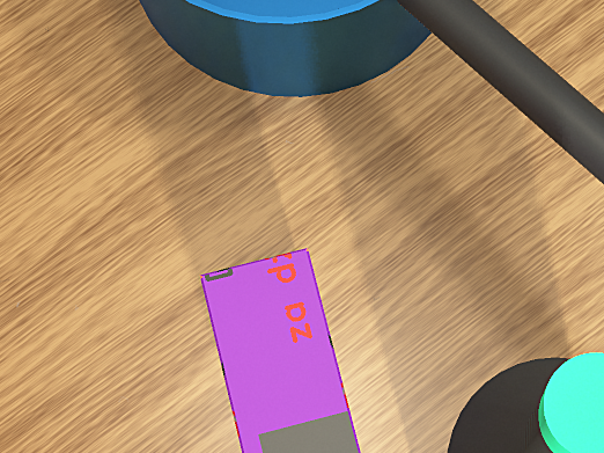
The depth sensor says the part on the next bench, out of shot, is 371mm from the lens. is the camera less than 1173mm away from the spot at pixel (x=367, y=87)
Yes.
